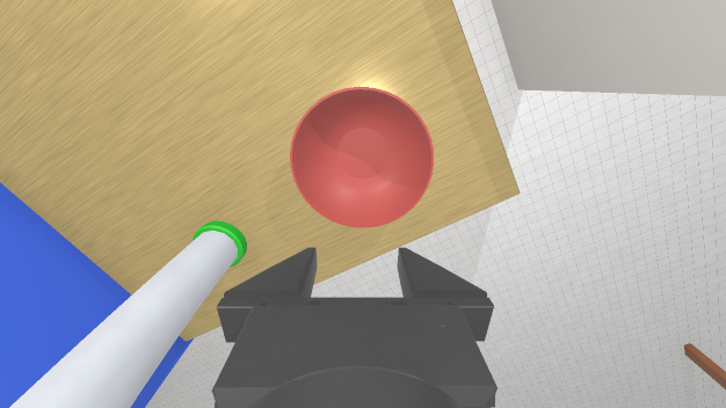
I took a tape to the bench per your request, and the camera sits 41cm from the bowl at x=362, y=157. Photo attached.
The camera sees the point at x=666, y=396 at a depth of 161.8cm.
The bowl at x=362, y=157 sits 41cm from the camera.
